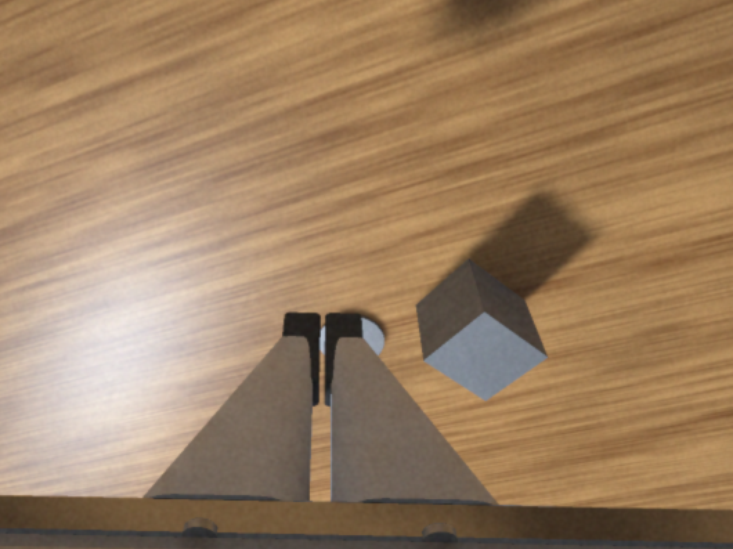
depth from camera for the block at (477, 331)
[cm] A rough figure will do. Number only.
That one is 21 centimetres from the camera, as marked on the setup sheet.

21

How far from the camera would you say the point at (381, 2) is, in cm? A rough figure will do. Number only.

18

